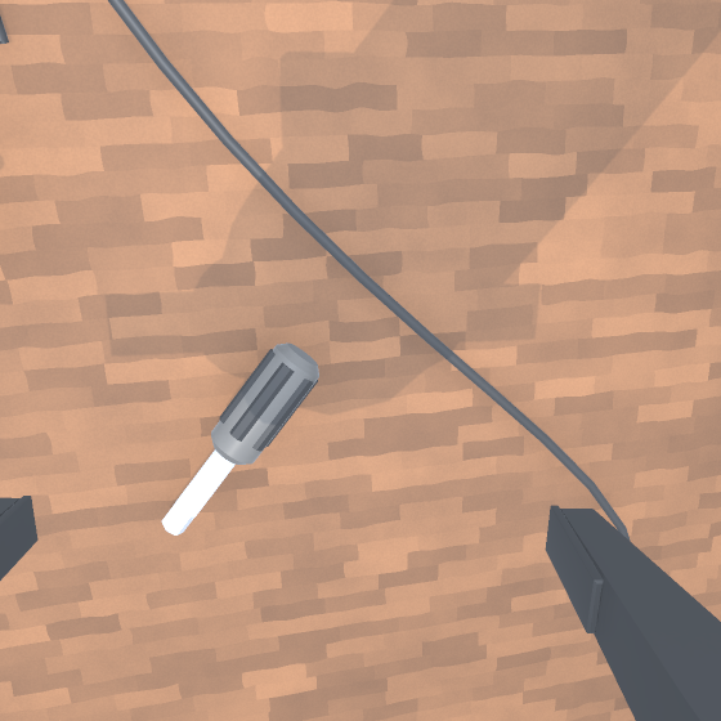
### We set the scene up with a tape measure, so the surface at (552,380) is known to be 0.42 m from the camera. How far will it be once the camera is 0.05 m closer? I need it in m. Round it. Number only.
0.37

